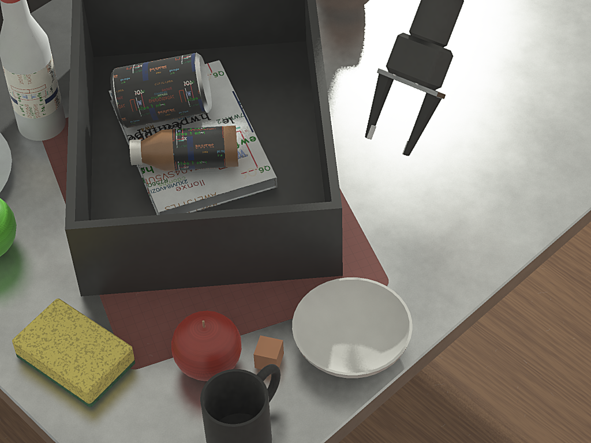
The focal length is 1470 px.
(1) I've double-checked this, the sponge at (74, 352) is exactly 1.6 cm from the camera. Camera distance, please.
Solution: 1.6 cm can't be right. It looks like about 1.59 meters.
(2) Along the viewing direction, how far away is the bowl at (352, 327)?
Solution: 1.63 meters
